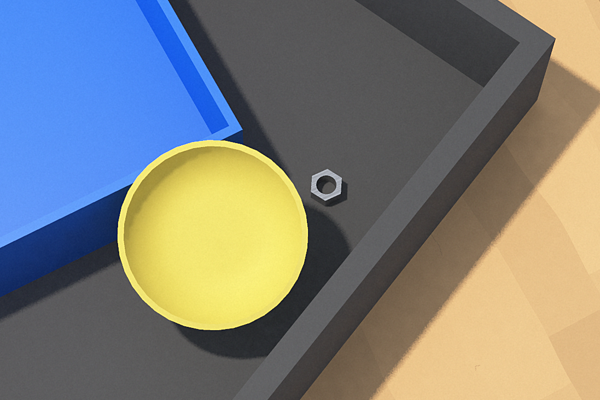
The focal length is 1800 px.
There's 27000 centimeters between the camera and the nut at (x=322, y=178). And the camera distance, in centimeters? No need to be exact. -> 27000 centimeters can't be right. It looks like about 97 centimeters.
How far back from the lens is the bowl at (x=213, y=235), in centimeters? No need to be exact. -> Its depth is about 92 centimeters.
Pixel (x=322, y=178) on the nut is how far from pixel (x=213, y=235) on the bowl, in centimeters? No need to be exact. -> 8 centimeters
